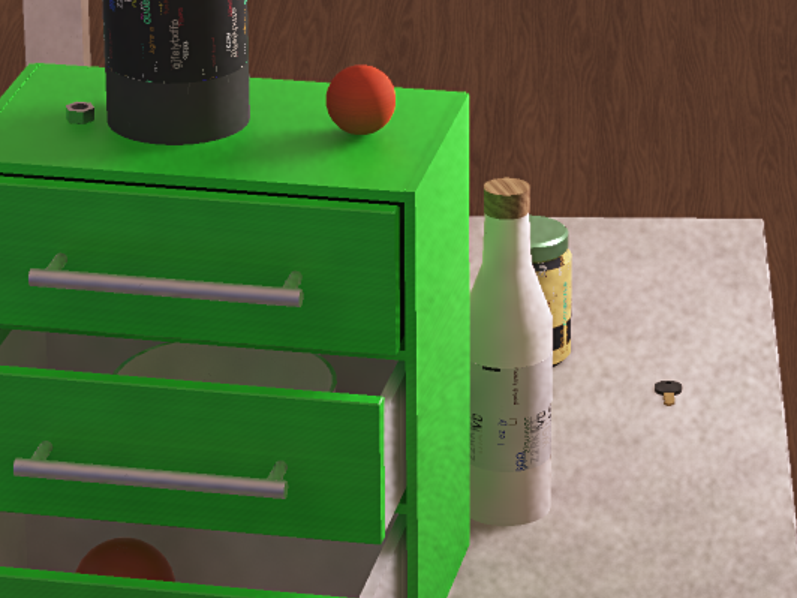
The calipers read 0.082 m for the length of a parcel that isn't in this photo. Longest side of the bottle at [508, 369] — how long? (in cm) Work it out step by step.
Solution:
Depth ≈ 269.2 cm
Endpoints: (510, 179), (510, 525)
Size in pixels = 525 − 179 = 346 px
Focal length ≈ 4110 px
True size = depth × size in pixels / focal length = 269.2 × 346 / 4110 = 22.7 cm
